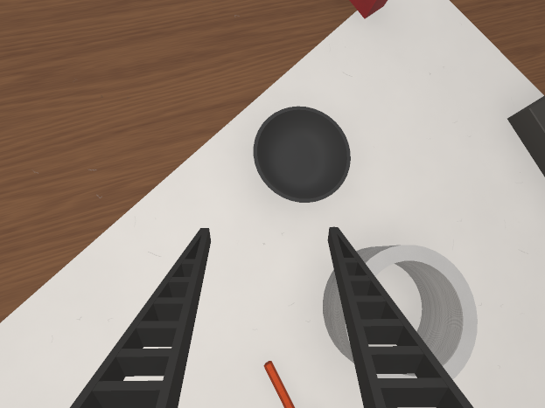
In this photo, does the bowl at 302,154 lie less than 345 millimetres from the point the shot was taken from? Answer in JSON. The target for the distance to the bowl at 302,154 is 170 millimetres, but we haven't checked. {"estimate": true}
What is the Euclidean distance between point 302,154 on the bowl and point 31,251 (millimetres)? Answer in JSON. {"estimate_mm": 218}
